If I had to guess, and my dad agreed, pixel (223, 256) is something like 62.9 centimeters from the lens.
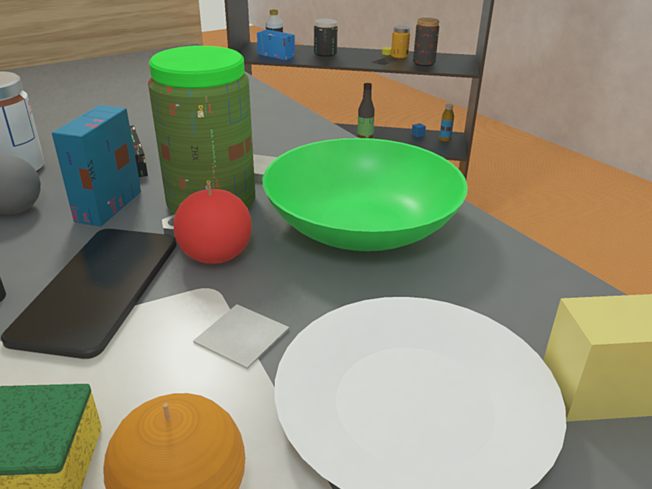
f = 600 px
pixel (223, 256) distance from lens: 49.9 centimeters
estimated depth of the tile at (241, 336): 43.9 centimeters
